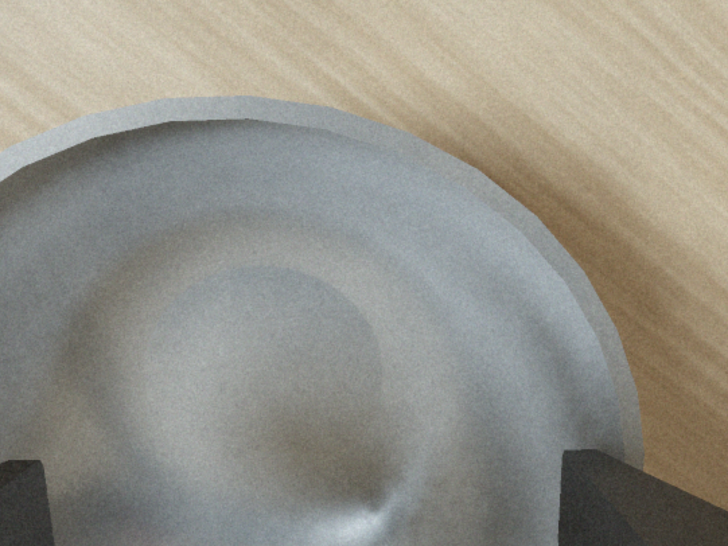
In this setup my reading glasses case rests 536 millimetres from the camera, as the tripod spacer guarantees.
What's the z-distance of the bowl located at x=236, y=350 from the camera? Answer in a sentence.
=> I'd say 164 millimetres.
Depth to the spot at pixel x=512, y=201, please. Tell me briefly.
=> About 112 millimetres.
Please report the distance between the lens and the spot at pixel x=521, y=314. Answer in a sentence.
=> That's 143 millimetres.
